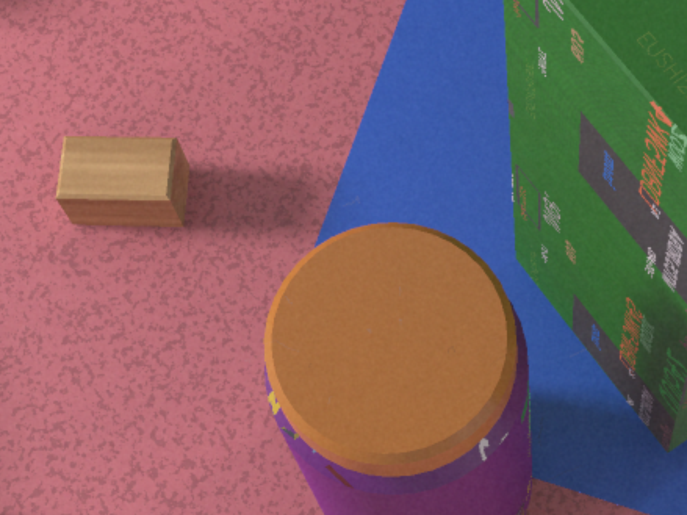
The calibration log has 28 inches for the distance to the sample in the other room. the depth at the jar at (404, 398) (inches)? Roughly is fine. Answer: 16 inches
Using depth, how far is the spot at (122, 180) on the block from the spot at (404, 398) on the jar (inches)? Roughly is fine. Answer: 7 inches
